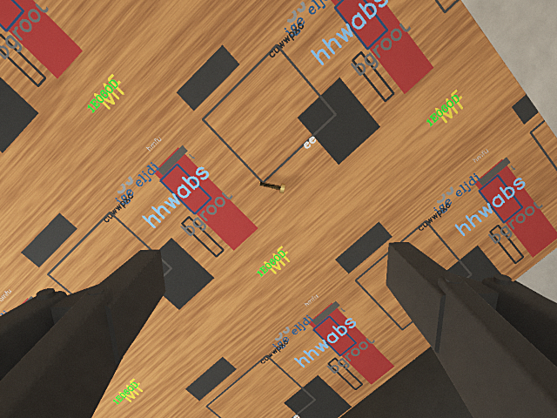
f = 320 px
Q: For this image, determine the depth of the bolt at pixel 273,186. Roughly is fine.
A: approx. 24 centimetres
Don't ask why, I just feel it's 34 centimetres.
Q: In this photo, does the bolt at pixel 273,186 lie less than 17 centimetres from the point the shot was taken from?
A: no
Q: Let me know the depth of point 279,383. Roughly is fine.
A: approx. 28 centimetres
